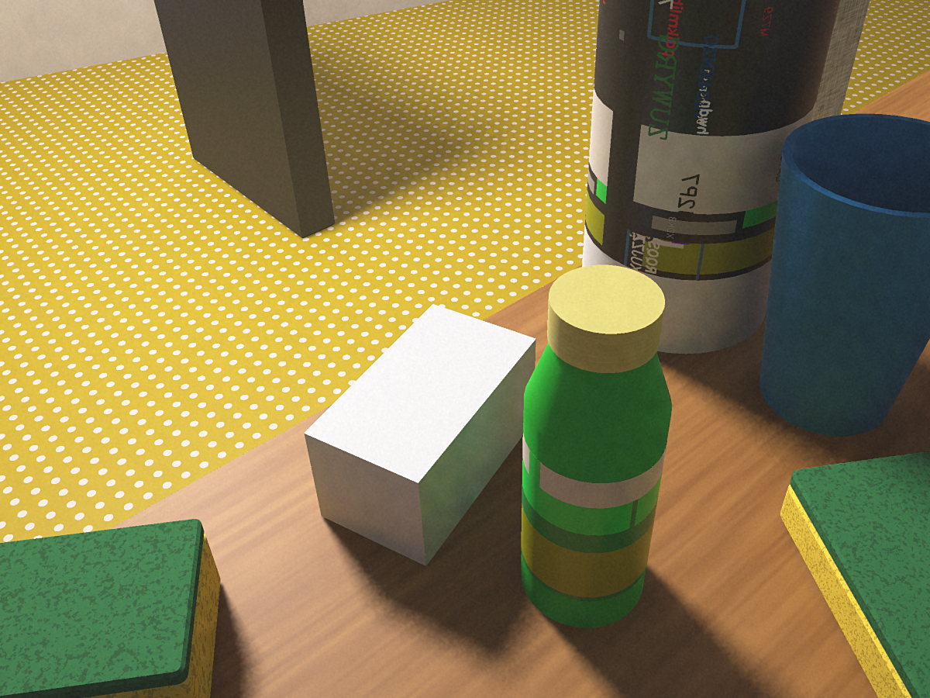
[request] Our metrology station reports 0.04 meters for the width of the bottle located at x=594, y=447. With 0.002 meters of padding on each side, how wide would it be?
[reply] 0.044 meters
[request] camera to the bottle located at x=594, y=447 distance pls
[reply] approx. 0.238 meters
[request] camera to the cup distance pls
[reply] approx. 0.299 meters
